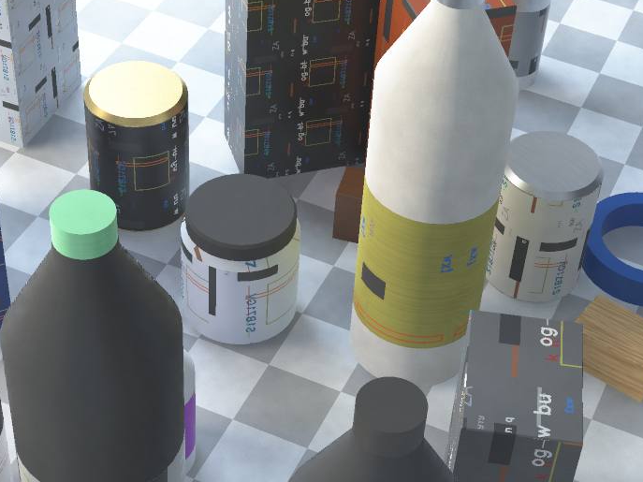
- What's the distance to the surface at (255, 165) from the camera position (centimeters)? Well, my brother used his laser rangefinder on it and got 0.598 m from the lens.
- 59.8 centimeters
